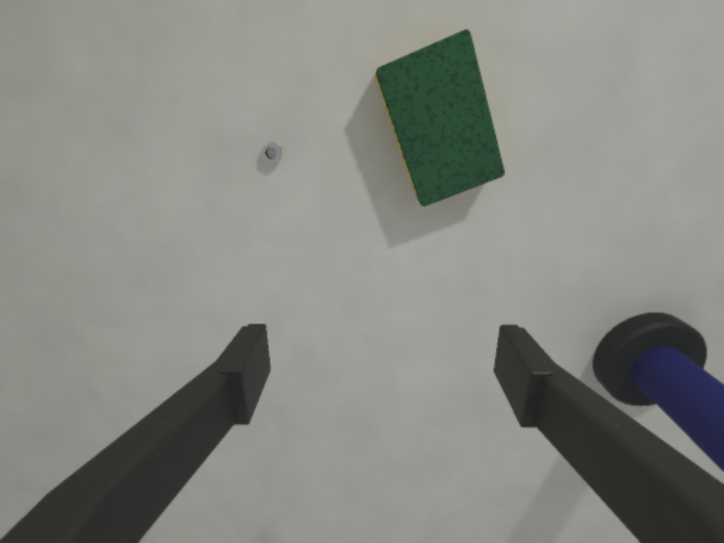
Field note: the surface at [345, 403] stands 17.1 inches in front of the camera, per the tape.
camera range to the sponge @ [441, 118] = 11.6 inches.
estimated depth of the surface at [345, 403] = 17.1 inches.
